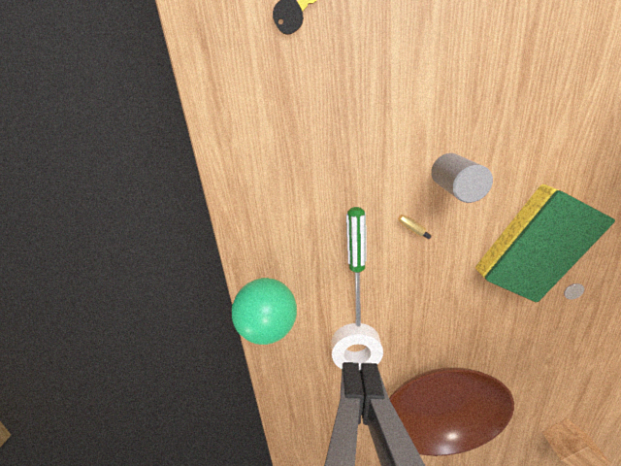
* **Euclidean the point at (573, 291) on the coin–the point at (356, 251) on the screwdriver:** 10 inches
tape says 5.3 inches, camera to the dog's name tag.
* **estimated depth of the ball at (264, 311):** 11.2 inches
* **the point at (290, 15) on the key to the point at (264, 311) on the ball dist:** 9.7 inches
